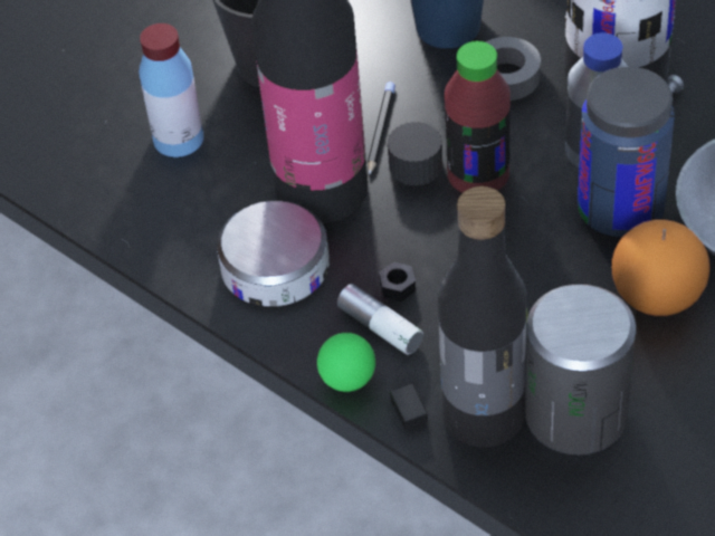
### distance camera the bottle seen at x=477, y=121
1.43 m.

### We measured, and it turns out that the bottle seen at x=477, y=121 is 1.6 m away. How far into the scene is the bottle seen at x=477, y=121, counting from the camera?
1.6 m.

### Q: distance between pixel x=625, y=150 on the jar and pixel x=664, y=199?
0.1 m.

